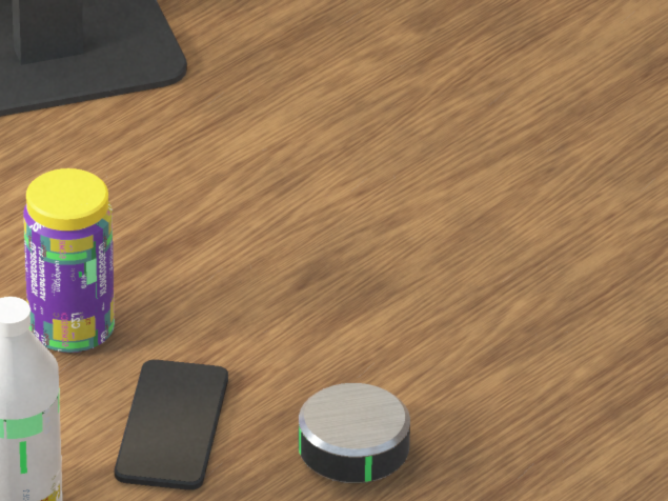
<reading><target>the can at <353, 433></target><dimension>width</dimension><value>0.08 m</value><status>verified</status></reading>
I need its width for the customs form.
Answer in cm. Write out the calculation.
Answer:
Actual span ≈ 8.0 cm (as stated)
There's nothing to calculate: the width is 8.0 cm.
